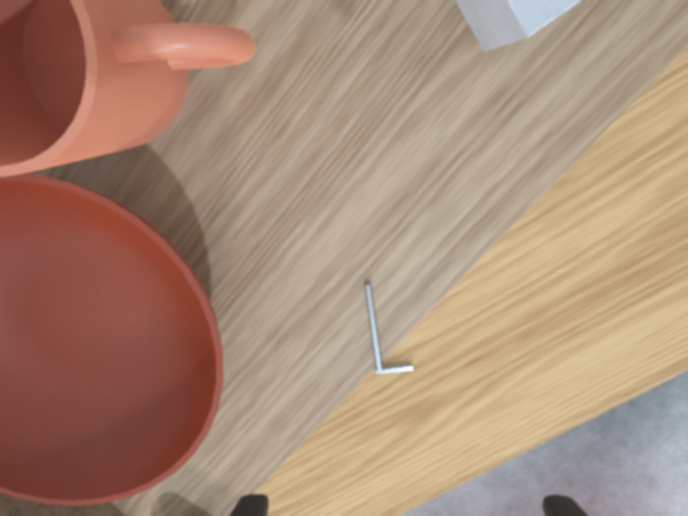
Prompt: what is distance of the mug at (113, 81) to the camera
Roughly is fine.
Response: 6 inches

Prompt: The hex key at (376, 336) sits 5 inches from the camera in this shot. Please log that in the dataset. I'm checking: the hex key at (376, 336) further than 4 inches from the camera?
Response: yes

